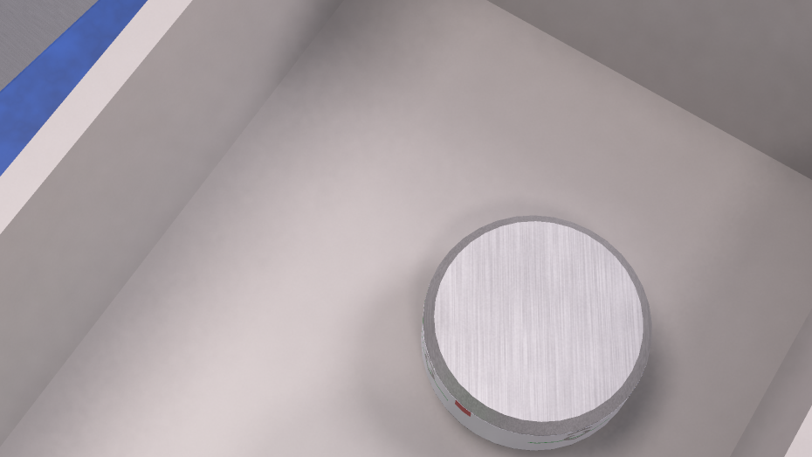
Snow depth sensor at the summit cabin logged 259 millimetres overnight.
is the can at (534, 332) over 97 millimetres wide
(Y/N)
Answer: N
